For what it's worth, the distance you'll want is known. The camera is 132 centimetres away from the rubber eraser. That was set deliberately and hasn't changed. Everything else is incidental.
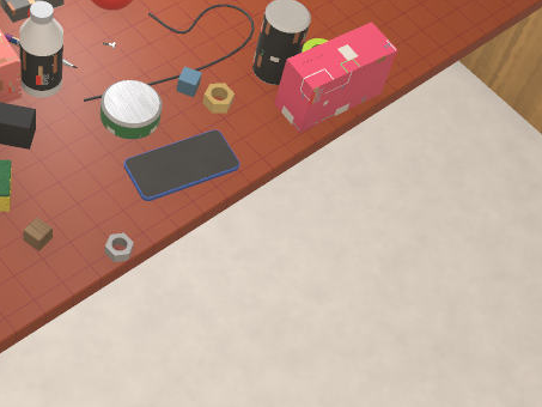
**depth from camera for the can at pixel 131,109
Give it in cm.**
148 centimetres.

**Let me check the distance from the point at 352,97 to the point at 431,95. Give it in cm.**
103 centimetres.

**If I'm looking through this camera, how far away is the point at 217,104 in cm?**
154 centimetres.

